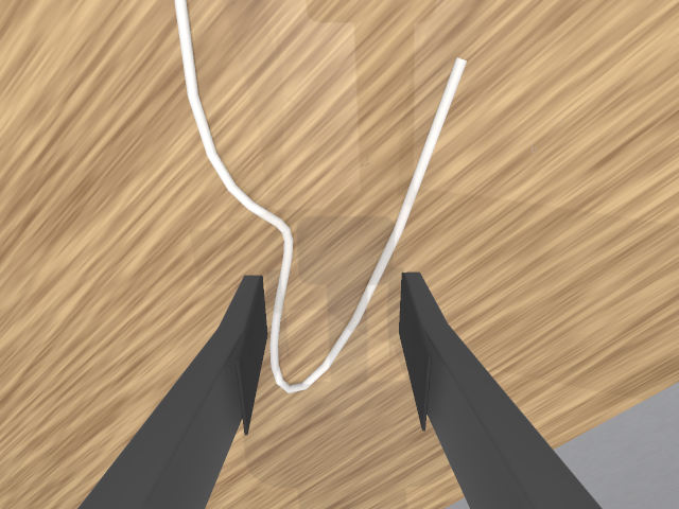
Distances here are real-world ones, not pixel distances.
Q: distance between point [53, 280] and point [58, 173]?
Around 4.7 cm, point to point.
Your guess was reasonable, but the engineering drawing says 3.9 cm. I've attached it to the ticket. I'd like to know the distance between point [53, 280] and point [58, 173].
Straight line: 3.9 cm.
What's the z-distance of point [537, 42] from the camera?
That's 12.4 cm.
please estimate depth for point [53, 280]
It's 15.9 cm away.
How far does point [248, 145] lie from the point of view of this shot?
13.7 cm from the camera.
